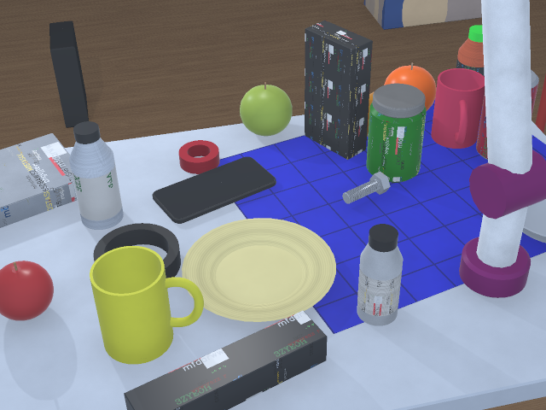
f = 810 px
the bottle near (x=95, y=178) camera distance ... 97.9 cm
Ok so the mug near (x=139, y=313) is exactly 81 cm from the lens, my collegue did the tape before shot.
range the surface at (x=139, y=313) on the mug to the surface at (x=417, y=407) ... 29.1 cm
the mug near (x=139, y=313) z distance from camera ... 81 cm
